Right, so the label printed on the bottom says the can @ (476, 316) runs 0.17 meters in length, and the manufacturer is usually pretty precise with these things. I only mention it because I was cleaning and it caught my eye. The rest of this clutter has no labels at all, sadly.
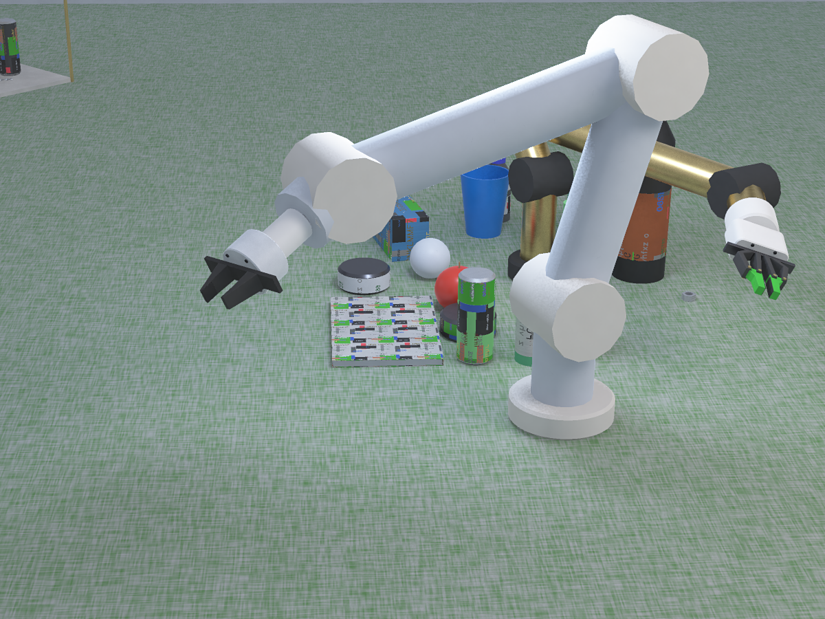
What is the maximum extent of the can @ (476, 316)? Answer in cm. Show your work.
True size = 17.0 cm (as stated)
No estimate is needed, so the answer is 17.0 cm.
